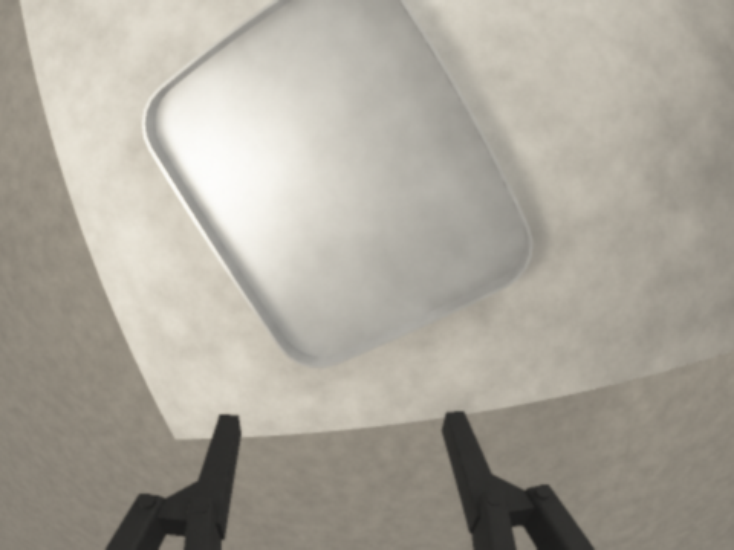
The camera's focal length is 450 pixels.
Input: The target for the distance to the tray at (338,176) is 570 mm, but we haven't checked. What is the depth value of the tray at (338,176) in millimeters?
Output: about 382 mm
